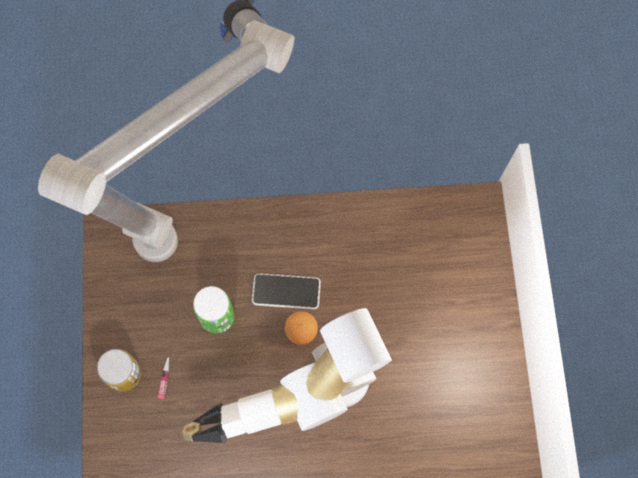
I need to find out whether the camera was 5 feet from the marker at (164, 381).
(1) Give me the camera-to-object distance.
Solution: 6.4 feet
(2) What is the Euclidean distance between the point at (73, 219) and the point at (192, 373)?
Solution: 3.7 feet
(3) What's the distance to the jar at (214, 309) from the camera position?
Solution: 6.1 feet
